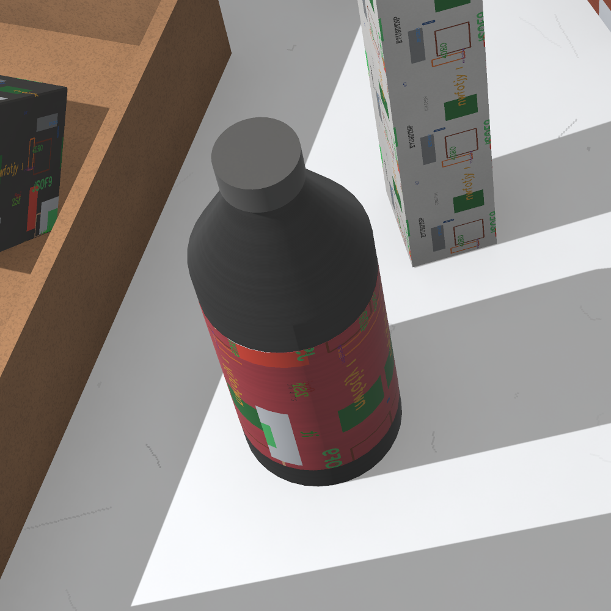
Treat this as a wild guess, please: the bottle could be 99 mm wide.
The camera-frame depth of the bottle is 573 mm.
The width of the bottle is 65 mm.
